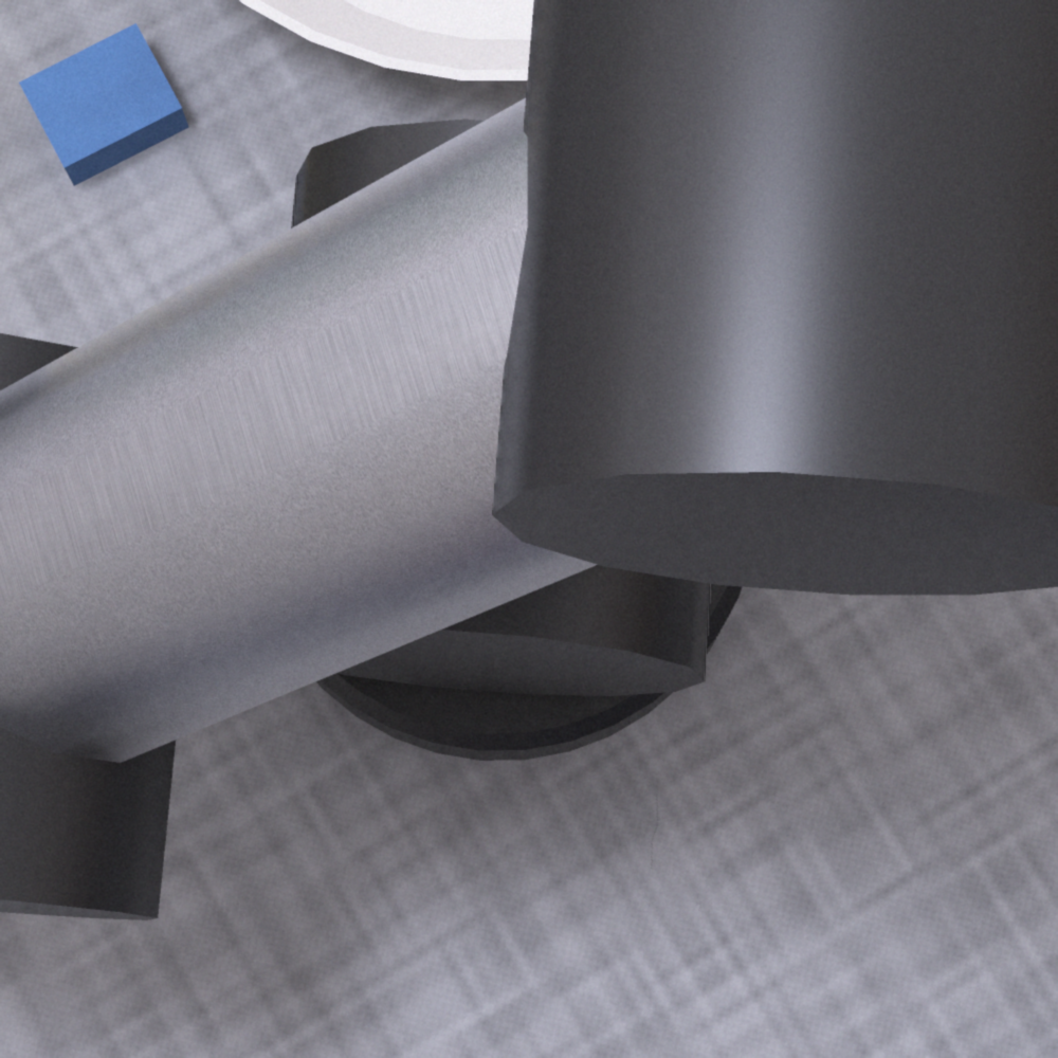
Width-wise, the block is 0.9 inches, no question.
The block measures 0.9 inches across.
